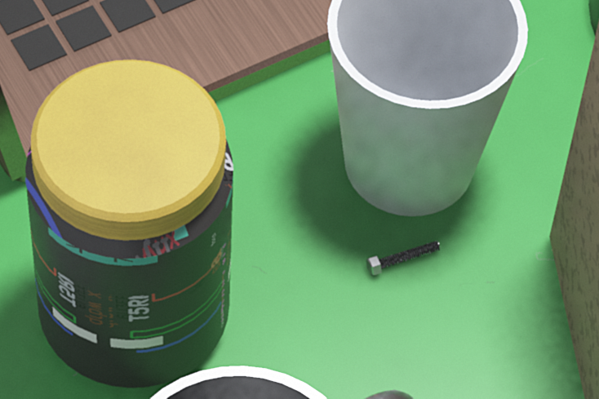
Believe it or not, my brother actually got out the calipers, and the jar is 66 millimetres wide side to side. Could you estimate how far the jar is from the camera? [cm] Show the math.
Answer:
Physical span = 6.6 cm, as given
Edge pixels: (30, 223), (231, 223)
Span in pixels = 231 - 30 = 201 px
Focal length ≈ 2490 px
Depth = focal length × physical span / span in pixels = 2490 × 6.6 / 201 = 81.8 cm
